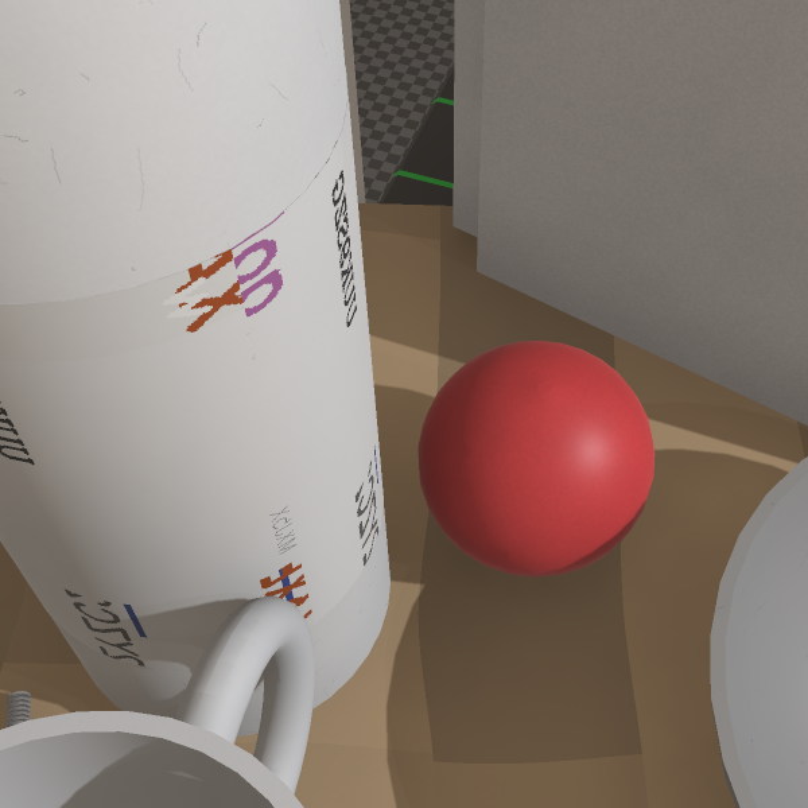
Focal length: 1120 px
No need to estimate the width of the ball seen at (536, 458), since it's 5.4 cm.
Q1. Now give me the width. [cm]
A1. 5.4 cm.

